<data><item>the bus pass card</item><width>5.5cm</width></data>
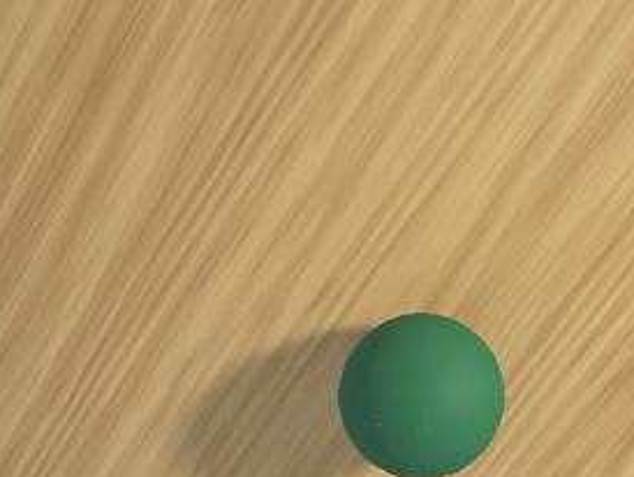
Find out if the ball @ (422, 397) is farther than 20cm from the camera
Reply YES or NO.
NO
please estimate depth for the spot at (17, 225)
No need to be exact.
22cm
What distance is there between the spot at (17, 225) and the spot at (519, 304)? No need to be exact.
12cm
